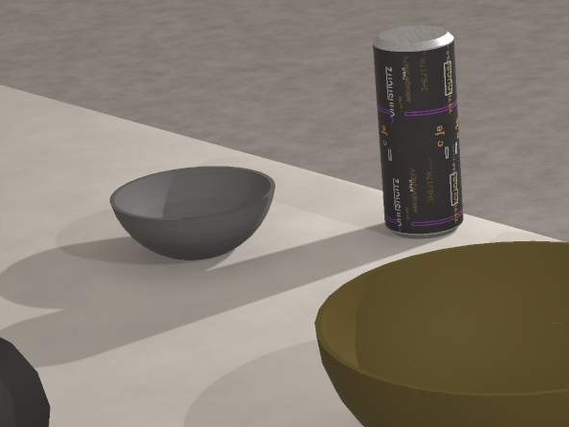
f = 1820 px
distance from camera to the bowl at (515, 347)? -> 0.975 m
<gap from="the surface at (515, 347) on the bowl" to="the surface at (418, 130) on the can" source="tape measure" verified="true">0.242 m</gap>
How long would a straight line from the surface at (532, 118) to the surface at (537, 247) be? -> 3.091 m
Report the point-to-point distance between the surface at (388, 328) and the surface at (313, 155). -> 2.941 m
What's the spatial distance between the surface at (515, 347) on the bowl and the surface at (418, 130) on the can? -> 0.242 m
